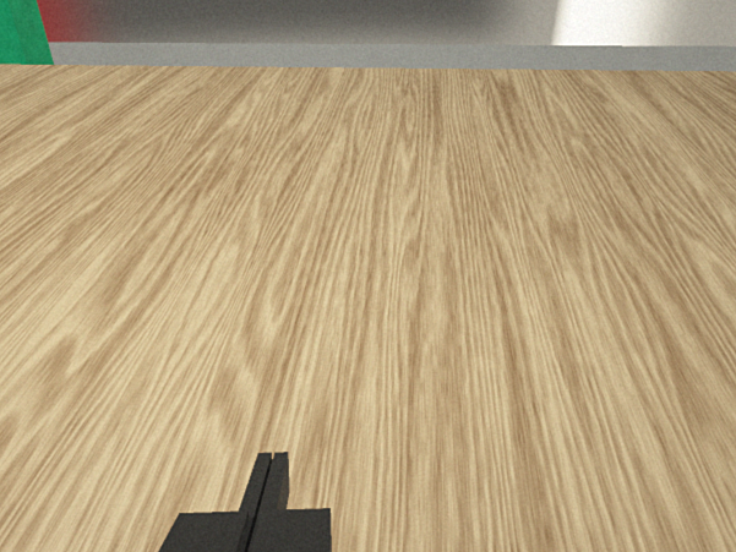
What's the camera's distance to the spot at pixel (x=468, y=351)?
Estimated at 11.8 inches.
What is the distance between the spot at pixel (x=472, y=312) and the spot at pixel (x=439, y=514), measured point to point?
~5.1 inches
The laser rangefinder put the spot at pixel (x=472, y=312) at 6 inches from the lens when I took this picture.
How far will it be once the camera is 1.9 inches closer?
It works out to 4.1 inches.
